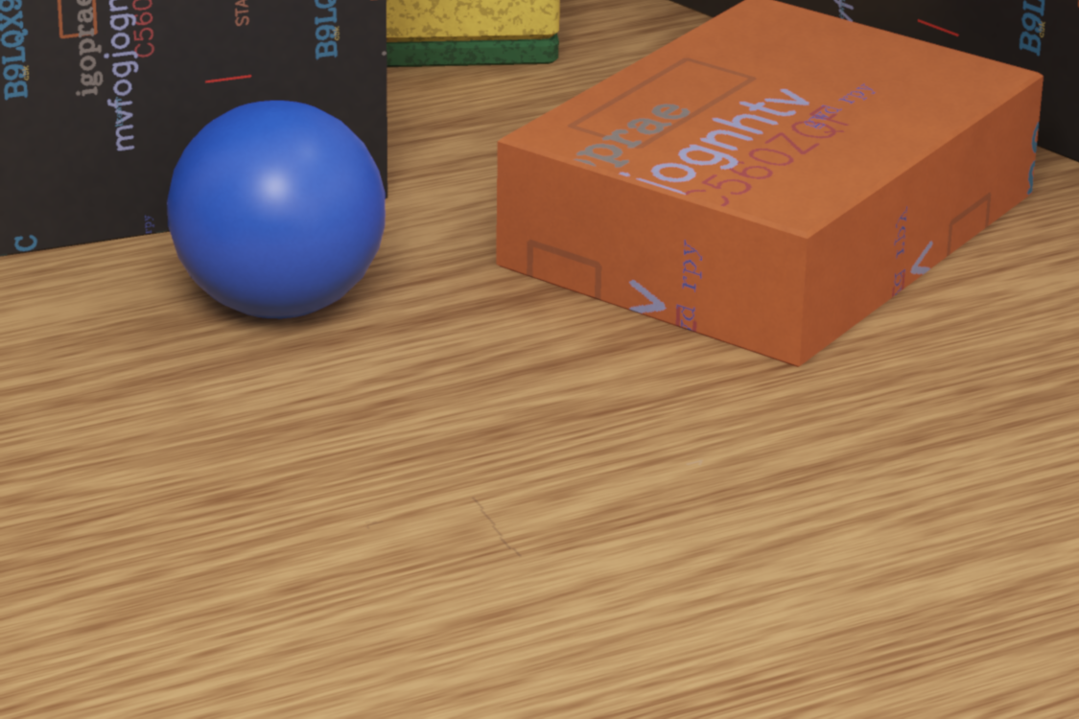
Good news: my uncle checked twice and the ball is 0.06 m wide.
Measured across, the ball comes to 0.06 m.
